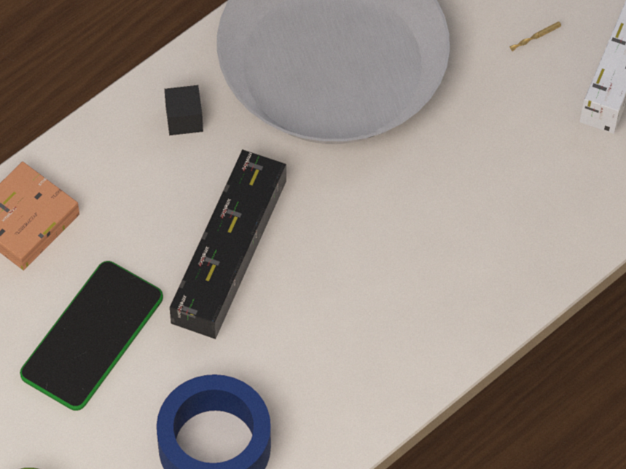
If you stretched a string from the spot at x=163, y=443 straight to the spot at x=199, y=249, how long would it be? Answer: Around 0.22 m.
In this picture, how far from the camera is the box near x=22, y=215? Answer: Around 2.51 m.
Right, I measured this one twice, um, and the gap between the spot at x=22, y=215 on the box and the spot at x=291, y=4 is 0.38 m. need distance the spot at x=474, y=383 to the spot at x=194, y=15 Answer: Around 1.3 m.
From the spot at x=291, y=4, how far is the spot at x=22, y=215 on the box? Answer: 0.38 m.
